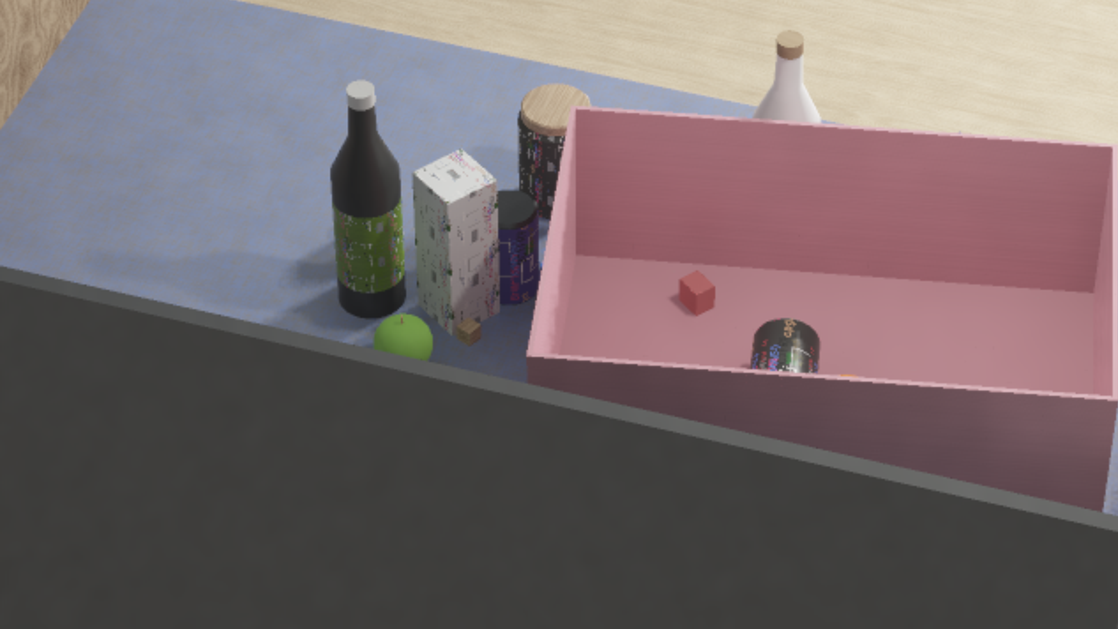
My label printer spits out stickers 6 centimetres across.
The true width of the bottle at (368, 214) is 7 centimetres.
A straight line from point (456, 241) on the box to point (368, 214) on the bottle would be 10 centimetres long.
